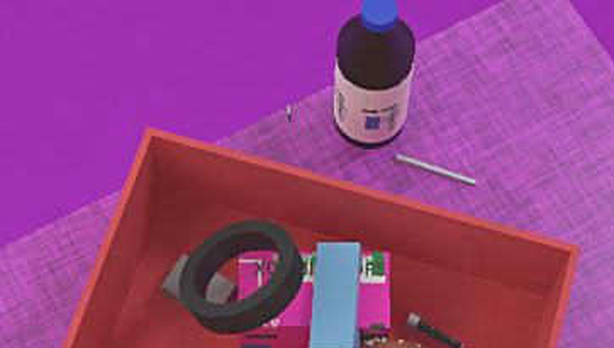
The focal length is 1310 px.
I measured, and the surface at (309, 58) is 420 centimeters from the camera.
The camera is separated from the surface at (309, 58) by 420 centimeters.
